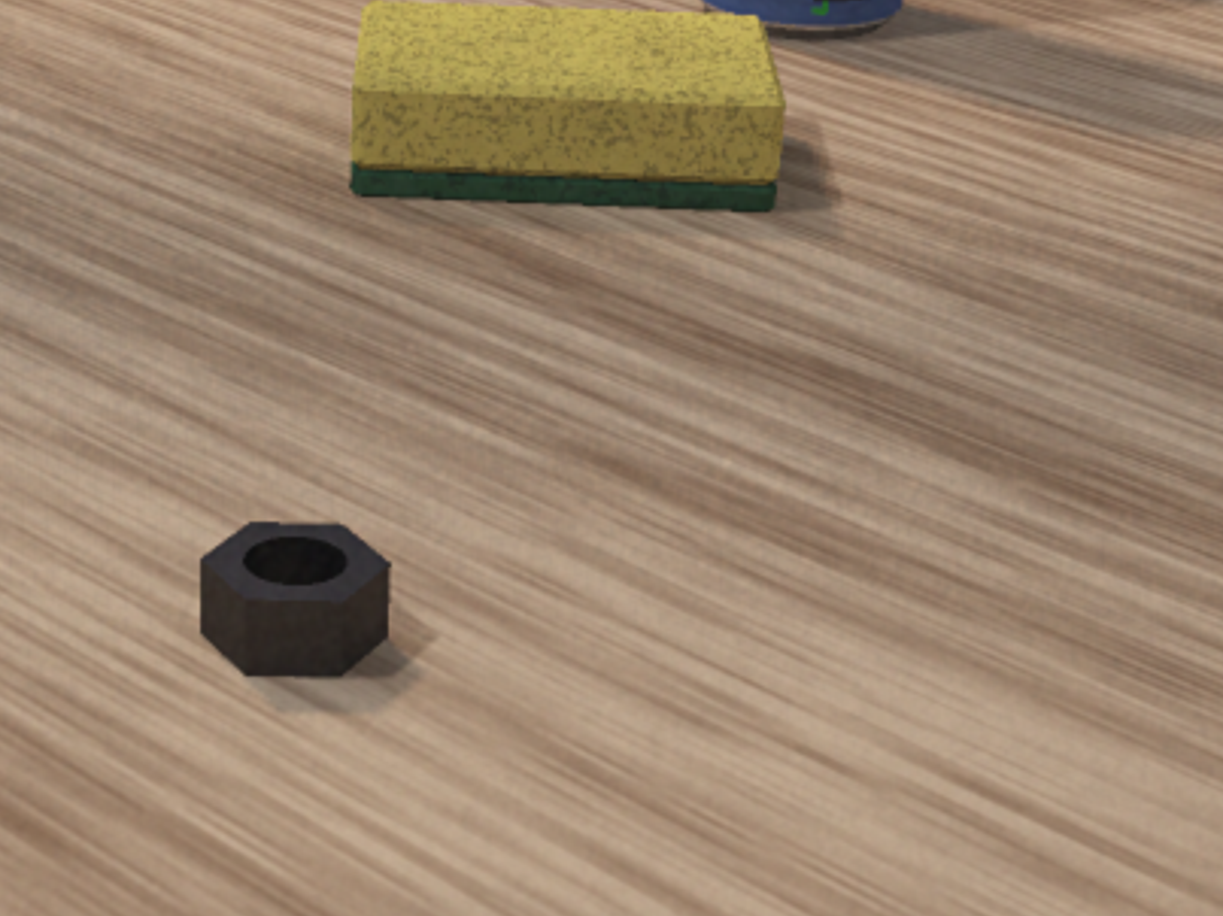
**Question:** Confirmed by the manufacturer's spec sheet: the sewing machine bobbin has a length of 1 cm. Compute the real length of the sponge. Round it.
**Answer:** Somewhere around 9 cm.

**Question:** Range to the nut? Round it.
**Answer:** About 43 cm.

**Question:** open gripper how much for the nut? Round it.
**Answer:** Roughly 3 cm.

